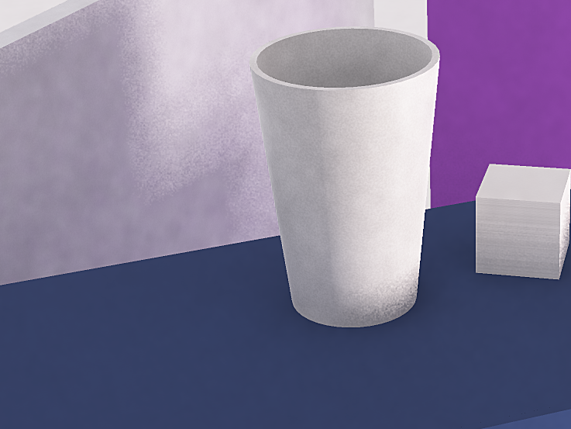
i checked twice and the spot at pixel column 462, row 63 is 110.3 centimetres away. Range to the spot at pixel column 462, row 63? 110.3 centimetres
